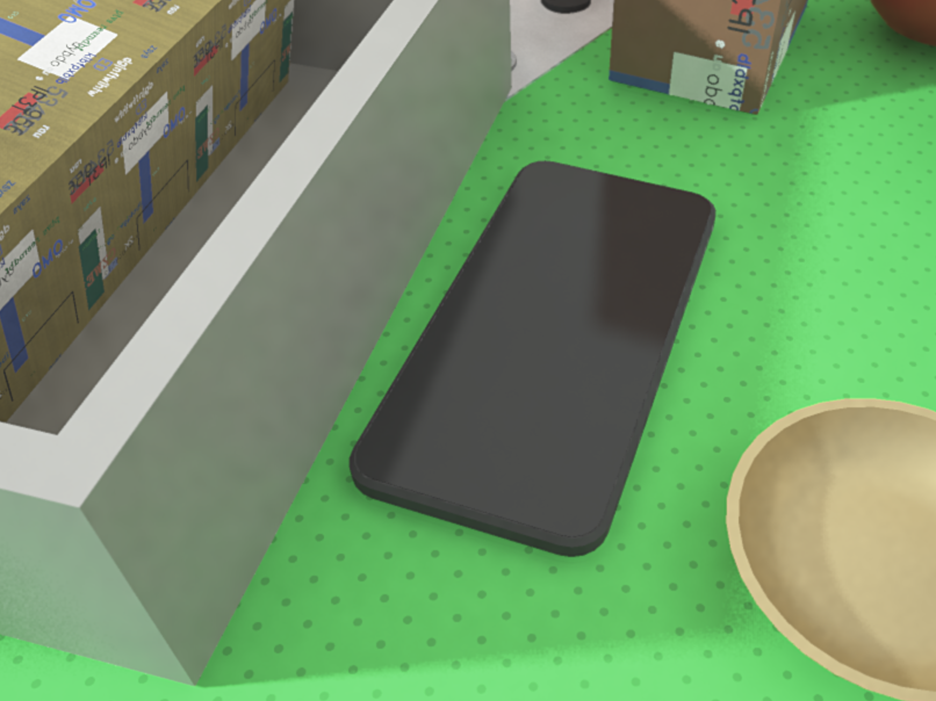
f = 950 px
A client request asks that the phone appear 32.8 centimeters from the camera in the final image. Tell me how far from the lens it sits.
27.9 centimeters

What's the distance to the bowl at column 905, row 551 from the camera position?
24.4 centimeters

